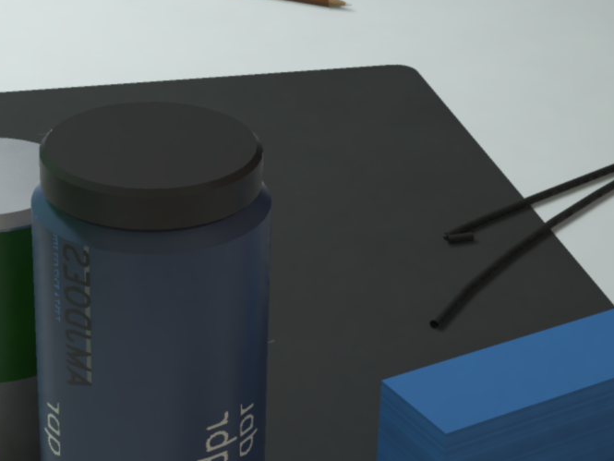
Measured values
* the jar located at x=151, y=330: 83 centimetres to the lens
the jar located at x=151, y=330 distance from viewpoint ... 83 centimetres
